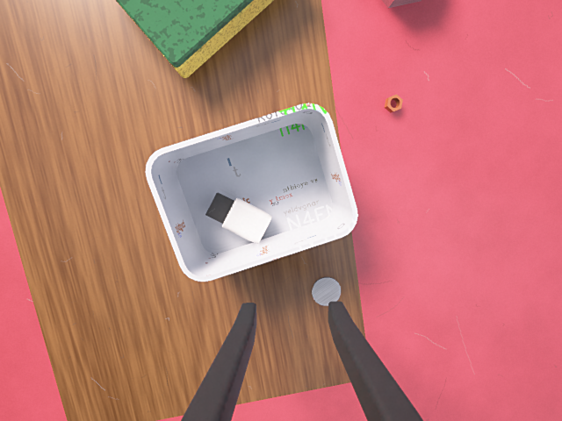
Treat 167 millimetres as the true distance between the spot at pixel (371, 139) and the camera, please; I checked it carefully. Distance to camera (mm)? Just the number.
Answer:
167
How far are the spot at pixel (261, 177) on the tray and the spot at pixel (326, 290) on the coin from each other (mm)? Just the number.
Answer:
75
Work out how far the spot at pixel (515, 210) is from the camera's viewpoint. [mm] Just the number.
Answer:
178
